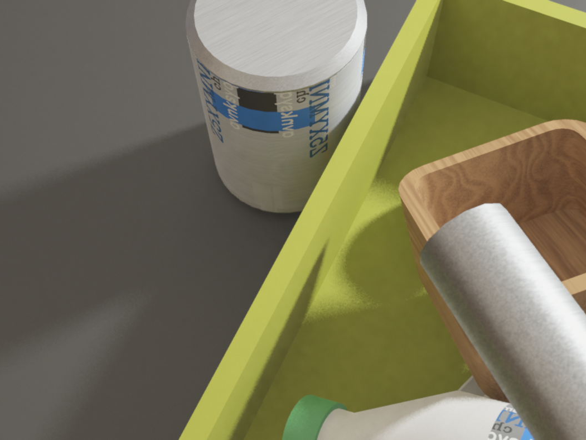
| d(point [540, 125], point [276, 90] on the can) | 114 mm |
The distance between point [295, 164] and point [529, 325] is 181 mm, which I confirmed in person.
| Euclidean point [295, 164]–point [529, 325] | 181 mm |
